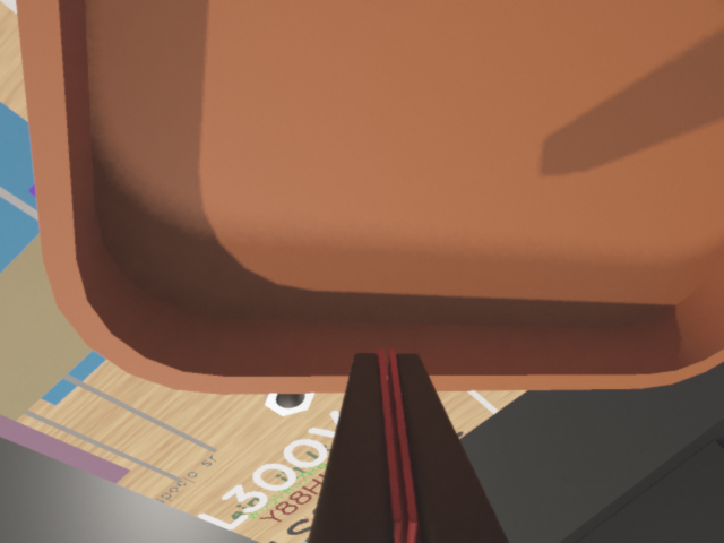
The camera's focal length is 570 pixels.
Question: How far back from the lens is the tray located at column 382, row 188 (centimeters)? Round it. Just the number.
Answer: 17

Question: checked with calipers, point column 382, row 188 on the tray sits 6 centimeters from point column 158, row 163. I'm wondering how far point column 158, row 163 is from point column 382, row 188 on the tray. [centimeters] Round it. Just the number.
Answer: 6

